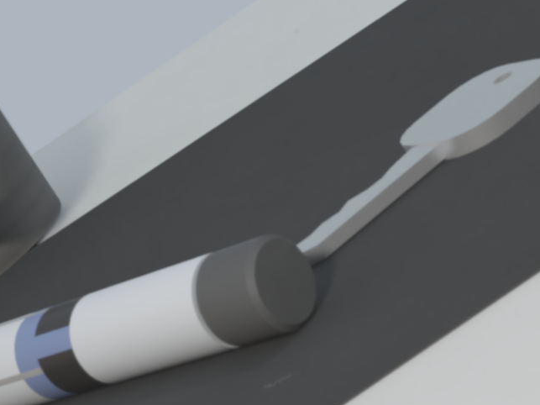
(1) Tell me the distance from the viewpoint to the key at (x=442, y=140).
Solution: Maybe 15 in.
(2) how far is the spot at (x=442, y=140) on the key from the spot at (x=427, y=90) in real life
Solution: Estimated: 2 in.
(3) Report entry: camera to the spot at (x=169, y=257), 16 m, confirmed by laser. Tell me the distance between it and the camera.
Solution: About 16 in, going by the photo. Is 16 m a typo?
